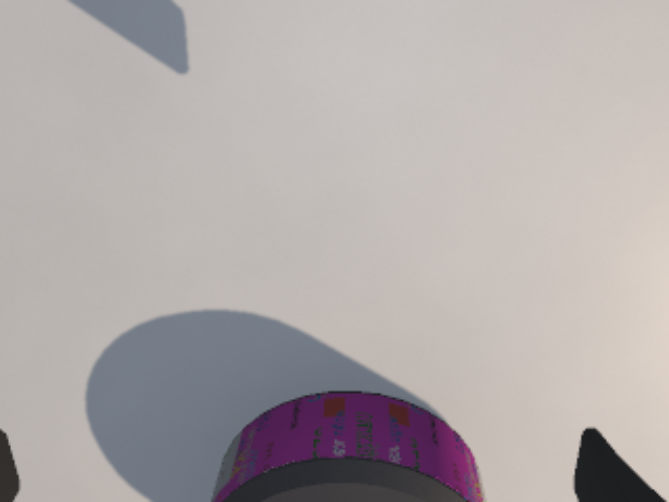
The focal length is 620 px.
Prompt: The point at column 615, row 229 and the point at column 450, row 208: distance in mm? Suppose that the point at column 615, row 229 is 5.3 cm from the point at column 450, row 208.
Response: 53

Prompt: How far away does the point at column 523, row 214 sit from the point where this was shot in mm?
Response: 194

